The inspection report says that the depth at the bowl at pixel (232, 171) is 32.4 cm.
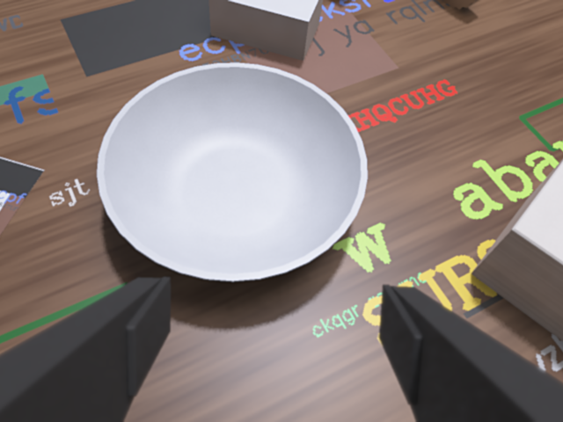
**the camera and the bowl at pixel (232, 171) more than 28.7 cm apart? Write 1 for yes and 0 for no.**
1

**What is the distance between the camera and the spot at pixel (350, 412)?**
25.8 cm

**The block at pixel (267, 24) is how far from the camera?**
36.9 cm

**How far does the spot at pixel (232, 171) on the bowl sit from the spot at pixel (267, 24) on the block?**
12.1 cm

